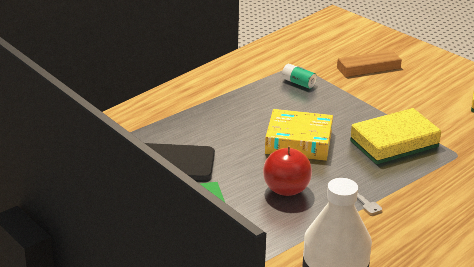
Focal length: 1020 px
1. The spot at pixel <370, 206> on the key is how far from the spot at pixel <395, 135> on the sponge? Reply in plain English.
They're about 5.7 inches apart.
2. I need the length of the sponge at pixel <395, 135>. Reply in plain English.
Roughly 4.6 inches at its longest.
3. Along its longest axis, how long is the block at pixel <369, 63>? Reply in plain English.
close to 4.1 inches
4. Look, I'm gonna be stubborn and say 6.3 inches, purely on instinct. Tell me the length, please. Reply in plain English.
That's around 4.1 inches.
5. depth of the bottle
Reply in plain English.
The bottle sits about 40.1 inches away.
